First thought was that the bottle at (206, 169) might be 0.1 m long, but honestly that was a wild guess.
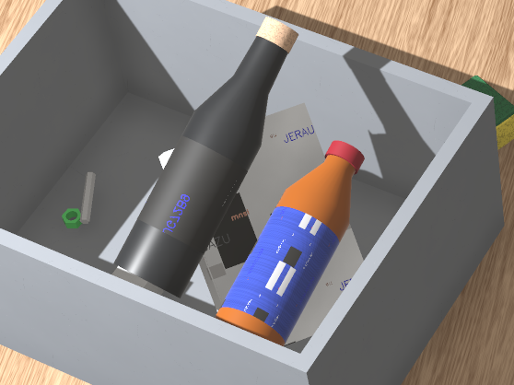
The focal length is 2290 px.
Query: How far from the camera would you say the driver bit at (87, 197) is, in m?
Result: 2.03 m
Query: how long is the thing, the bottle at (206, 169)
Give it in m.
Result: 0.23 m
